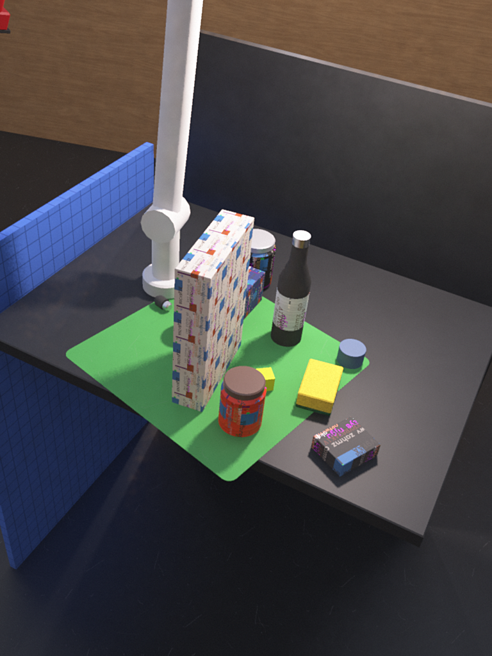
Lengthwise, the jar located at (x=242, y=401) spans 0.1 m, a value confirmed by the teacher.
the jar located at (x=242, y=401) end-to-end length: 0.1 m.
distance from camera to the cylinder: 1.1 m.
